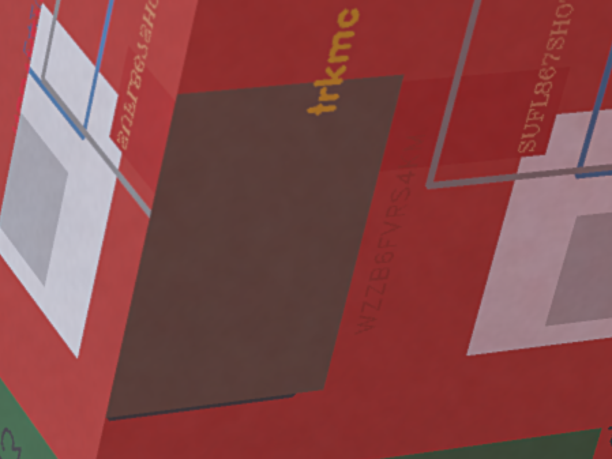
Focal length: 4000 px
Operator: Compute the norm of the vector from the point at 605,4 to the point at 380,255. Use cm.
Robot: 2.4
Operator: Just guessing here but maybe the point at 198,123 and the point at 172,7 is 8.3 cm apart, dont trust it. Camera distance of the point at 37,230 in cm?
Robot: 29.3
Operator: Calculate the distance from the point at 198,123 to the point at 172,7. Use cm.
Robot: 0.9
